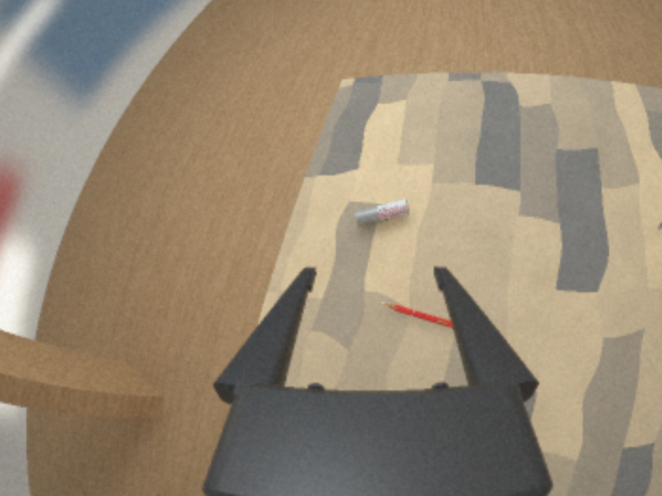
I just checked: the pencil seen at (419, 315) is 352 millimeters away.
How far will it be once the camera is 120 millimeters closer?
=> That would be 232 millimeters.
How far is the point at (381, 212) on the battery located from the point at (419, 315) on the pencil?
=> 140 millimeters
